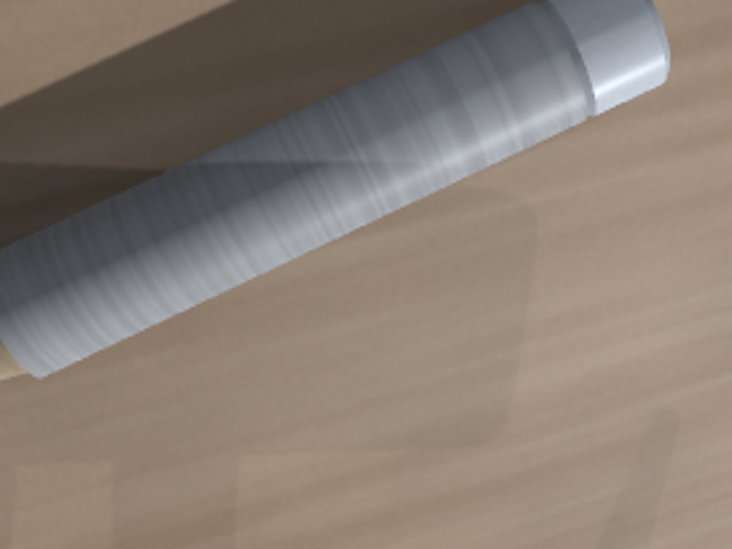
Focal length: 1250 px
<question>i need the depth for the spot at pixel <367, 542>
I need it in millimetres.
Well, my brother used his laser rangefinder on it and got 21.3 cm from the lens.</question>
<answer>213</answer>
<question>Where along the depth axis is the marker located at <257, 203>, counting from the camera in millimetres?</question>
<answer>151</answer>
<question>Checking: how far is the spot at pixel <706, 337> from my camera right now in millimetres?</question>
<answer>206</answer>
